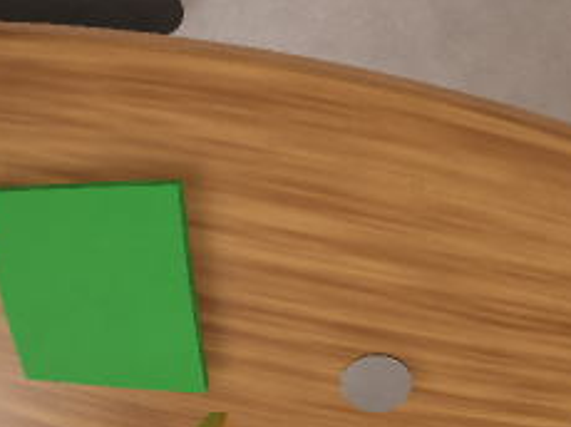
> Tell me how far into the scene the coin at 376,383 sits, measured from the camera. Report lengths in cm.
approximately 17.5 cm
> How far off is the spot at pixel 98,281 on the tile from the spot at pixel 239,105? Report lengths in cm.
approximately 7.1 cm
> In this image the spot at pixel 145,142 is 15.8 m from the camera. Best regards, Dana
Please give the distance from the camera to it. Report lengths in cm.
I think there's been a mix-up: it looks like 15.8 cm, not 15.8 m.
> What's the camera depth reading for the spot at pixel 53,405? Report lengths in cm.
approximately 20.1 cm
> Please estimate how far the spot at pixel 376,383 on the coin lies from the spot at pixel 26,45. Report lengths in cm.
approximately 15.2 cm
